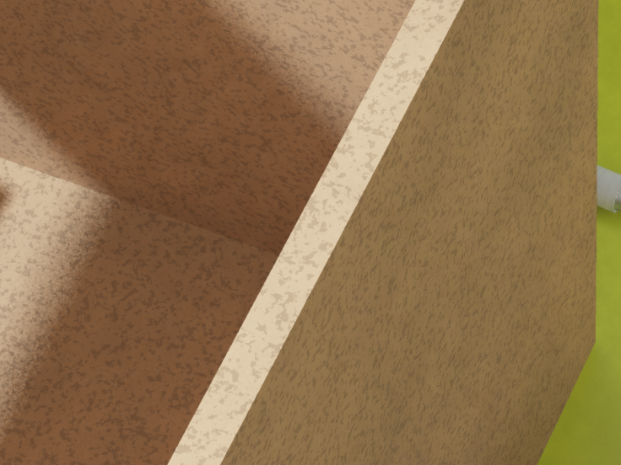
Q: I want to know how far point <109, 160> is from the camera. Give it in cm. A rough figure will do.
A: 89cm
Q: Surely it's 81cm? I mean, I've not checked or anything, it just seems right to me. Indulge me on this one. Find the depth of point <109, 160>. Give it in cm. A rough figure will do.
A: 89cm
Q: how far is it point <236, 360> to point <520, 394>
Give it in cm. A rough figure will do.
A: 20cm
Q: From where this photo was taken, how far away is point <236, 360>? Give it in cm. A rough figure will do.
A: 62cm
